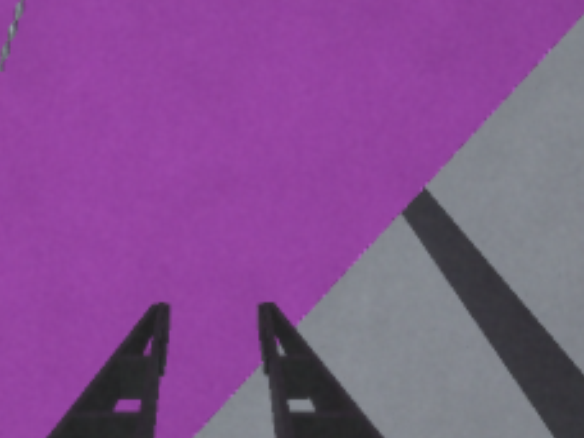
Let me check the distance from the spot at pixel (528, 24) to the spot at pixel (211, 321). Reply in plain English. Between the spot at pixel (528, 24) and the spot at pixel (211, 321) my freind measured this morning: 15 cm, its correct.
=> Going straight from the spot at pixel (528, 24) to the spot at pixel (211, 321) covers 15 cm.
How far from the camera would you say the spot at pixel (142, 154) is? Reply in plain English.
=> The scene depth at the spot at pixel (142, 154) is 21 cm.
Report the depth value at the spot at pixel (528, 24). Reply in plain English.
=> The scene depth at the spot at pixel (528, 24) is 20 cm.
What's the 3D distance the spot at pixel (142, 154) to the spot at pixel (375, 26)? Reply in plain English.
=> The Euclidean distance from the spot at pixel (142, 154) to the spot at pixel (375, 26) measures 9 cm.
